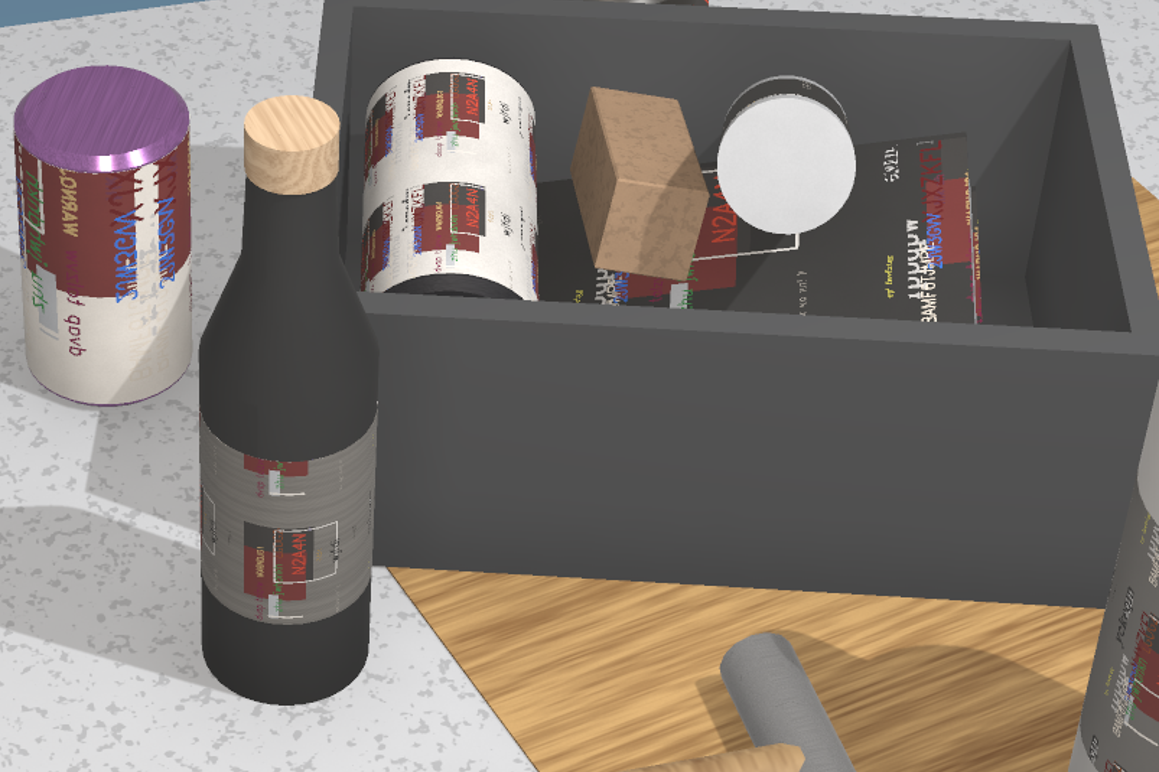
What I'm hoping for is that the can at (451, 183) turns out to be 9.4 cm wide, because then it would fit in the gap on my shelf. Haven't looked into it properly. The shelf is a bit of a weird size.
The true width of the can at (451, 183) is 6.5 cm.
